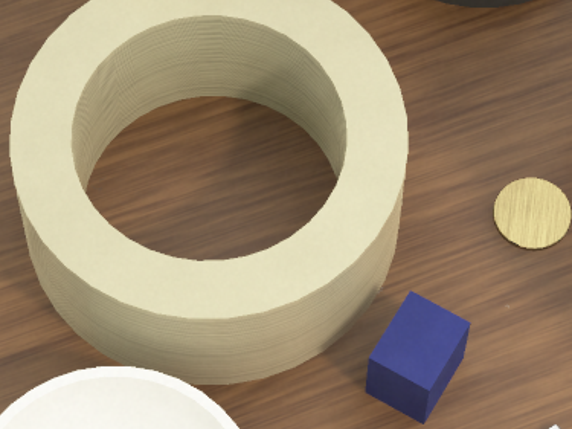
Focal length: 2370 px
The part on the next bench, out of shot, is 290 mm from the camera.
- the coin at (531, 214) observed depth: 693 mm.
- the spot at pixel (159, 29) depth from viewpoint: 669 mm.
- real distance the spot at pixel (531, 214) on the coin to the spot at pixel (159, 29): 122 mm.
